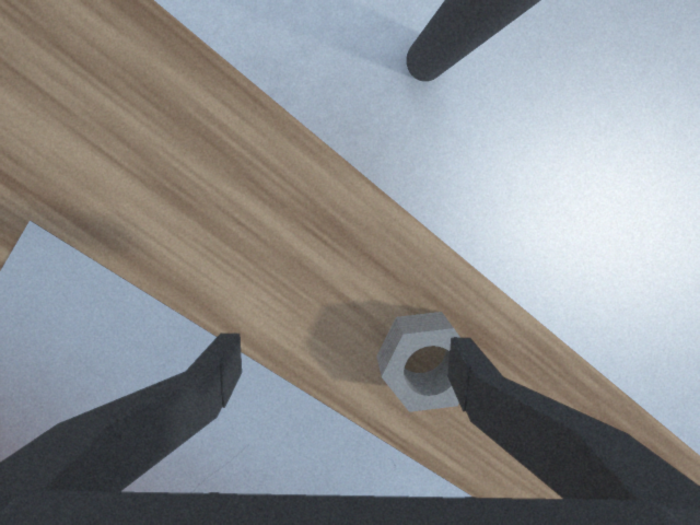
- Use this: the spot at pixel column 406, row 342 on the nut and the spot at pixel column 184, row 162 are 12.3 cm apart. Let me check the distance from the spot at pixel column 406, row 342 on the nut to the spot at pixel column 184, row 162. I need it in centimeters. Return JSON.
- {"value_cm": 12.3}
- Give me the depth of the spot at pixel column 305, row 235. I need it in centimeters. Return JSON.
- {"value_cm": 18.8}
